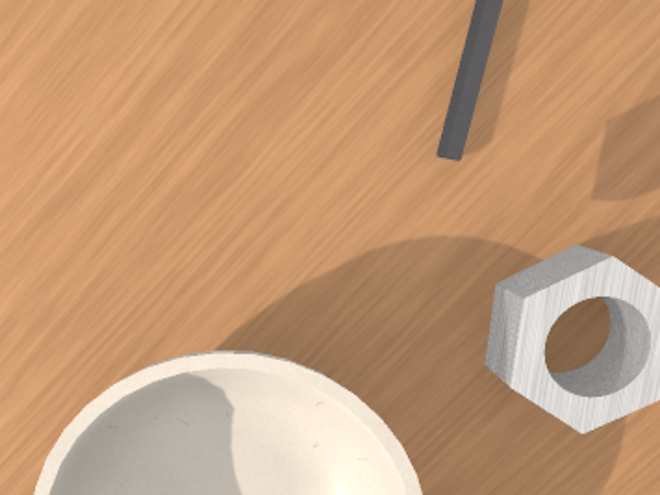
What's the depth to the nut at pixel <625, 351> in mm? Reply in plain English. It's 172 millimeters away.
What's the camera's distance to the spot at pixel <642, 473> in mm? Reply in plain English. Looks like 186 millimeters.
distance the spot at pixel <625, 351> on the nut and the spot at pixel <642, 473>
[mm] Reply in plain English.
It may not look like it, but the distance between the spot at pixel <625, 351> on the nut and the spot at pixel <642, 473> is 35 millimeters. 35 millimeters
